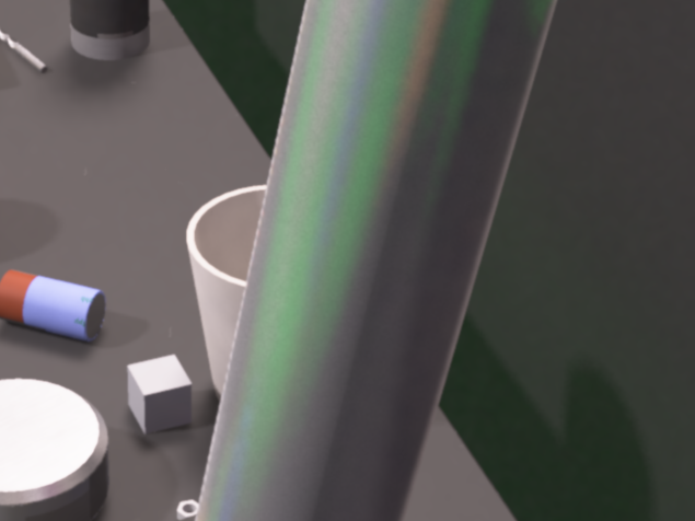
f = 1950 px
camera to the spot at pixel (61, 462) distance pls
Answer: I'd estimate 33.3 in.
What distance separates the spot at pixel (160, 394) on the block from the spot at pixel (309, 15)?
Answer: My estimate is 16.5 in.
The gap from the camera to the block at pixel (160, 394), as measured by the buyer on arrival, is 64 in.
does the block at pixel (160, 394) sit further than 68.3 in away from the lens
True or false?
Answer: False.
